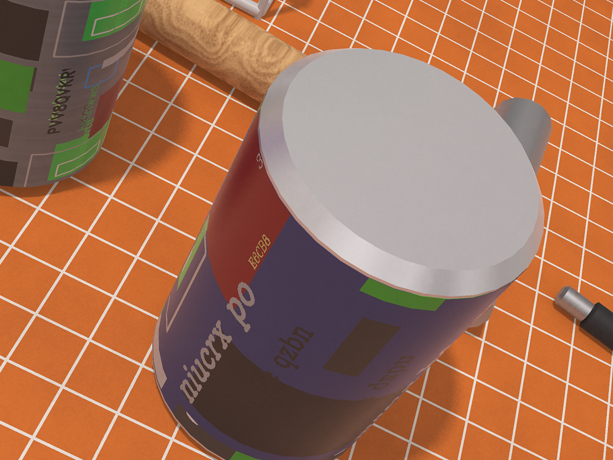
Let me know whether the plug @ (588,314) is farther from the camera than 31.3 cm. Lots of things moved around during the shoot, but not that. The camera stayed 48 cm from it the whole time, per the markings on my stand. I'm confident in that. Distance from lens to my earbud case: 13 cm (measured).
Yes
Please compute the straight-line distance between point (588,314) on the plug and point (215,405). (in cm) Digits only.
22.6
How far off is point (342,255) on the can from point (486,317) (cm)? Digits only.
19.7
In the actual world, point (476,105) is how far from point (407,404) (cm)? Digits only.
15.9
